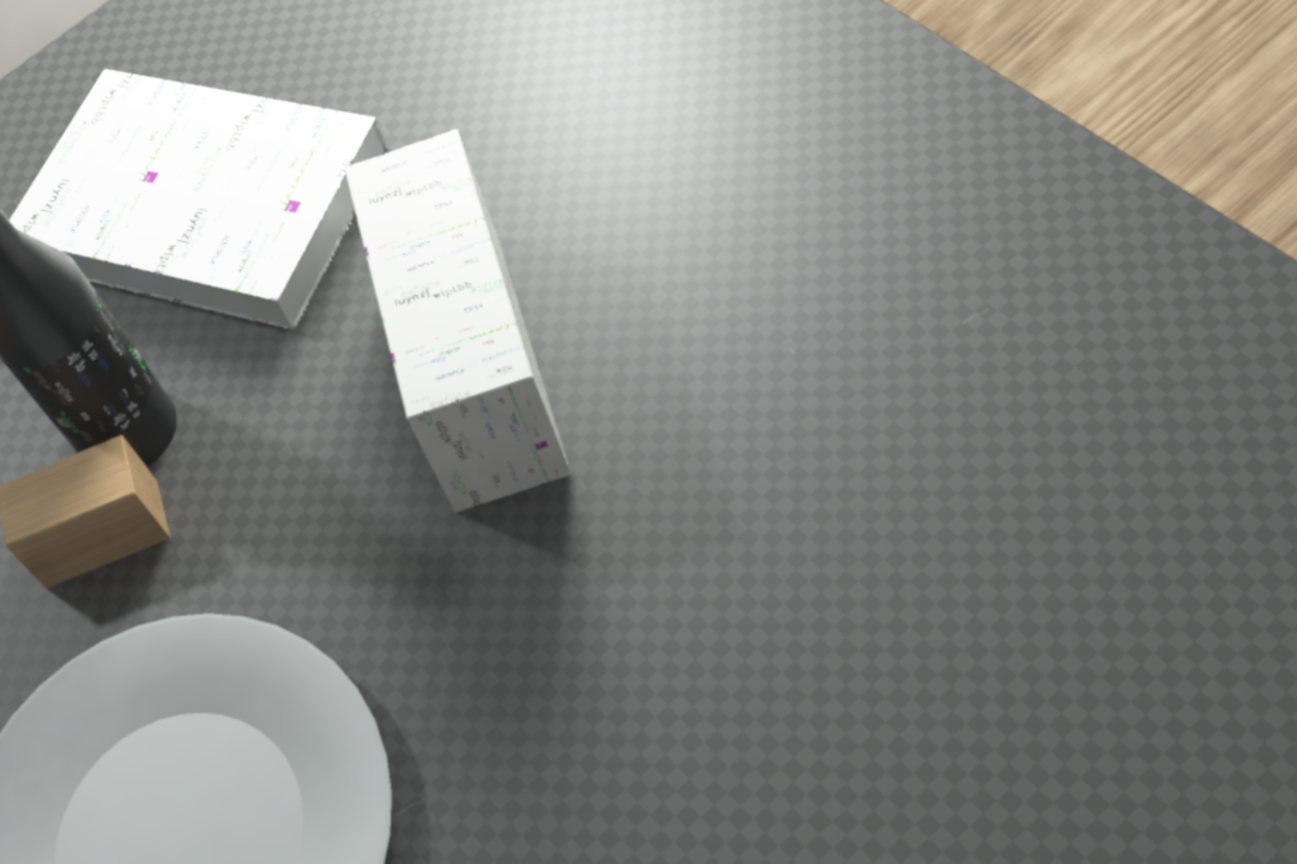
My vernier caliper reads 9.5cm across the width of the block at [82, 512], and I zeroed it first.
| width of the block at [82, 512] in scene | 9.5cm |
